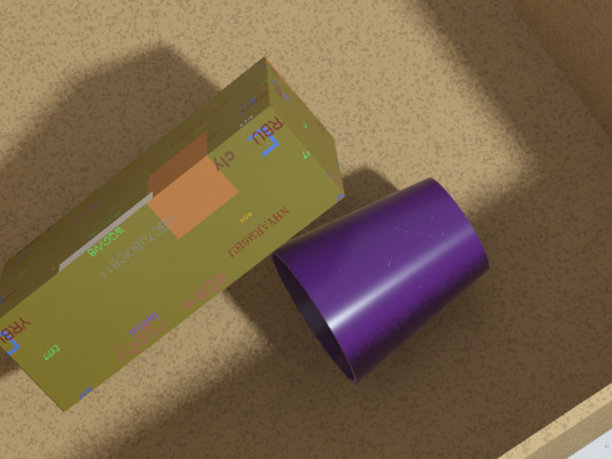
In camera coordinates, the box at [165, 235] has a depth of 915 mm.
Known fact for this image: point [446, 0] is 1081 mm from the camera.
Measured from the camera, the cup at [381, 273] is 958 mm away.
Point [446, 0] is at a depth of 1081 mm.
